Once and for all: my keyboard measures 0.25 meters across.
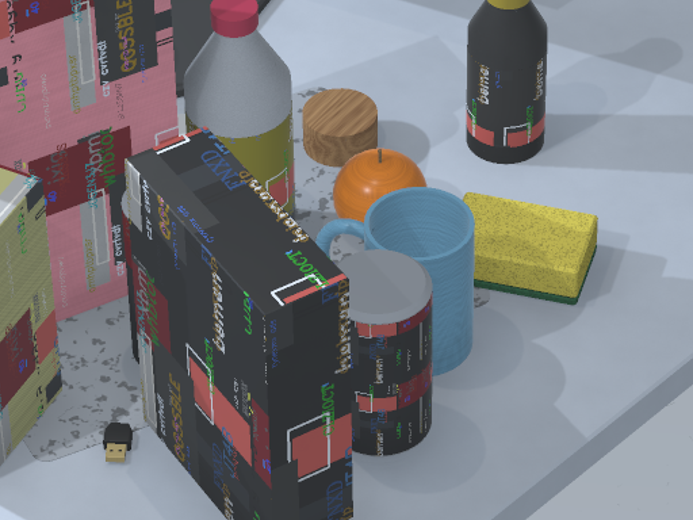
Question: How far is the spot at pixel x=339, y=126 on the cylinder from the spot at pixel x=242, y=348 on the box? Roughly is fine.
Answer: 0.4 meters

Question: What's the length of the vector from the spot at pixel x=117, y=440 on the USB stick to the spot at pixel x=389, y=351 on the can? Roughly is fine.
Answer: 0.2 meters

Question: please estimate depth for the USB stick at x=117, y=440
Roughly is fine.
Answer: 2.2 meters

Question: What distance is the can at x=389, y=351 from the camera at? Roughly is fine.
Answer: 2.1 meters

